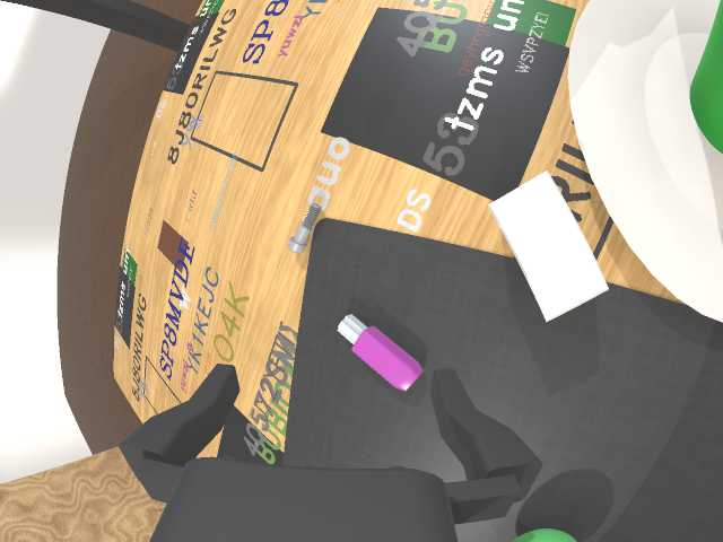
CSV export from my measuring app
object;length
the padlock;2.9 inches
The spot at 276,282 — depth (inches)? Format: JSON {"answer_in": 9.6}
